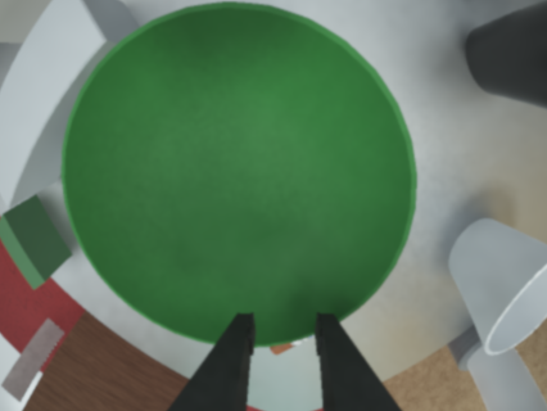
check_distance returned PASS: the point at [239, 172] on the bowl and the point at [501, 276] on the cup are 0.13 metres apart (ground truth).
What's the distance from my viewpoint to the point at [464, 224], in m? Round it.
That's 0.12 metres.

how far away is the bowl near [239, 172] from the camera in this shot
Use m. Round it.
0.11 metres.

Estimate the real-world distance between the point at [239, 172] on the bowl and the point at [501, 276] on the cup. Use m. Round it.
I get 0.13 metres.

